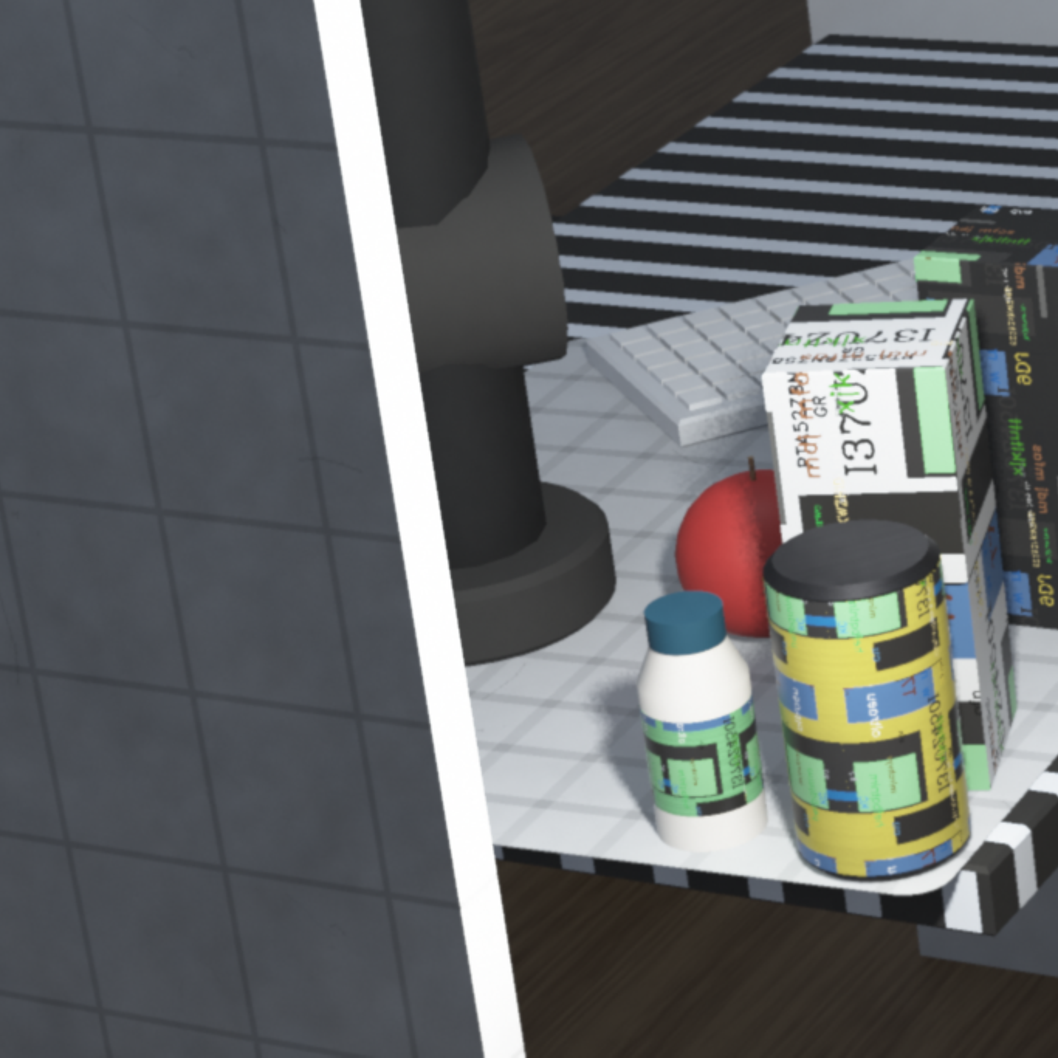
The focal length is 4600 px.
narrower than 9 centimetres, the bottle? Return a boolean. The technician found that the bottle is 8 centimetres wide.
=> true
